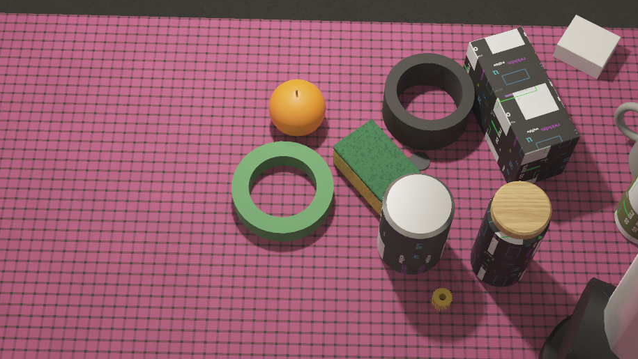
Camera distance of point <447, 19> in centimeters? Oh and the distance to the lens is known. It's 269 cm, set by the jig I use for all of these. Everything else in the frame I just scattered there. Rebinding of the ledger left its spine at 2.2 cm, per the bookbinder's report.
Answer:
269 centimetres.
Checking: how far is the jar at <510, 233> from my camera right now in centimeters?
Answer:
121.9 centimetres.
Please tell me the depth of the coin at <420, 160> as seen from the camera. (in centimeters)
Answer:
146.2 centimetres.
